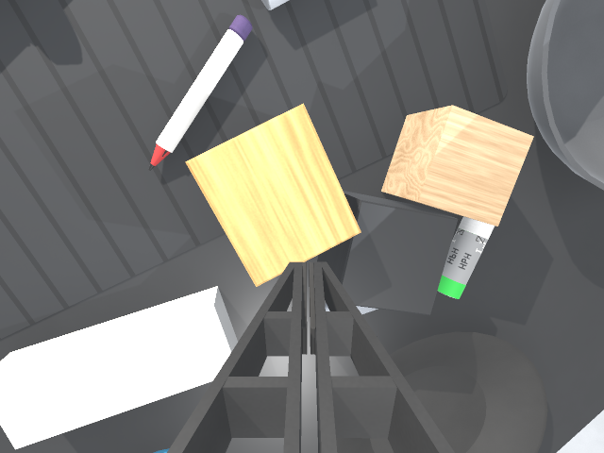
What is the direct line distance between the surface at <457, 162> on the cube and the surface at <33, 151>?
20.9 centimetres
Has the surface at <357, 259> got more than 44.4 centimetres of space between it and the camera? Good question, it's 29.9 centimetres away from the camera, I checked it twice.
Nope
